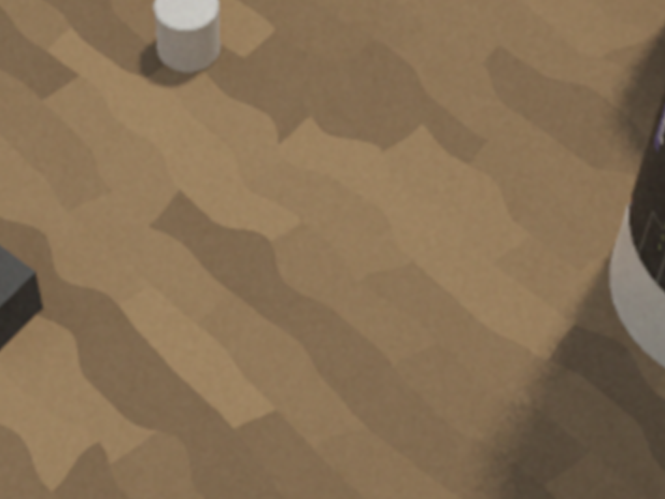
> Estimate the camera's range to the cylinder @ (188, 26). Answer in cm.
Approximately 66.5 centimetres
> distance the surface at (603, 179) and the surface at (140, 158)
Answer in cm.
Approximately 18 centimetres
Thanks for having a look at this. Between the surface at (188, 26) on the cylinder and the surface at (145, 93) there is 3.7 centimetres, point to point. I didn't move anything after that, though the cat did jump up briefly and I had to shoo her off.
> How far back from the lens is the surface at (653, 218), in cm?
Approximately 60 centimetres
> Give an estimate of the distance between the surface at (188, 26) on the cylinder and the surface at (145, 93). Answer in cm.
3.7 centimetres
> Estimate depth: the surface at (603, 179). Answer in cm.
Approximately 69.2 centimetres
